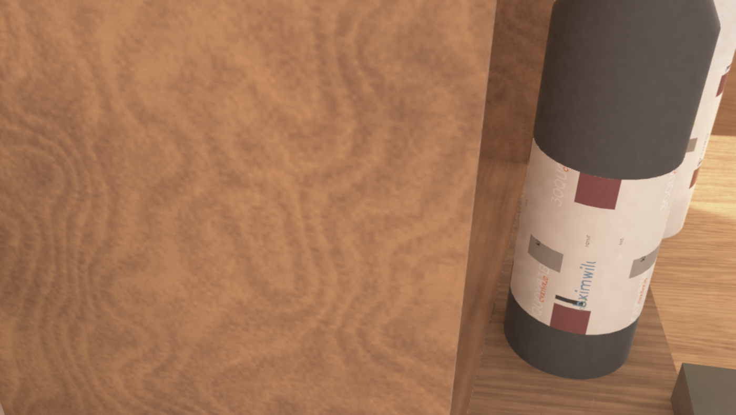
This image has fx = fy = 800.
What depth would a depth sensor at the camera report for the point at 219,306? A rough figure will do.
36 centimeters.

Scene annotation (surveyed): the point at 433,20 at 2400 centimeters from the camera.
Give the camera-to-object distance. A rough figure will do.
I think there's been a mix-up: it looks like 26 centimeters, not 2400 centimeters.

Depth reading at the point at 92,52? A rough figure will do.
30 centimeters.

